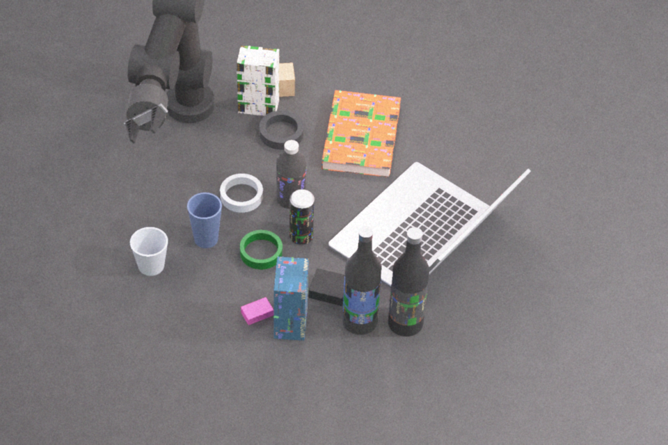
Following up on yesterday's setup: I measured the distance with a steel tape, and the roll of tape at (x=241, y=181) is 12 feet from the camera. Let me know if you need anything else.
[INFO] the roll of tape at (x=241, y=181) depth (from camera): 12 feet
